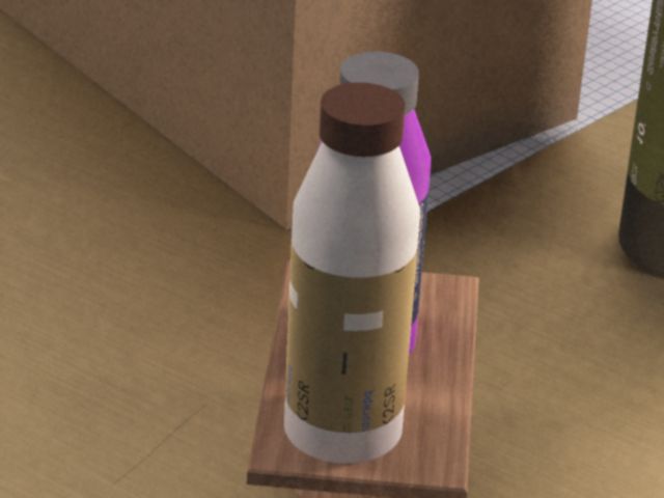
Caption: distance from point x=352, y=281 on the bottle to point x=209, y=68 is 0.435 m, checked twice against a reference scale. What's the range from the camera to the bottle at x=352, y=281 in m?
0.982 m
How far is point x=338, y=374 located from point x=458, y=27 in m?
0.43 m
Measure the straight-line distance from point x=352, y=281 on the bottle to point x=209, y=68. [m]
0.435 m
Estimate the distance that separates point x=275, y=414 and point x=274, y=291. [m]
0.247 m
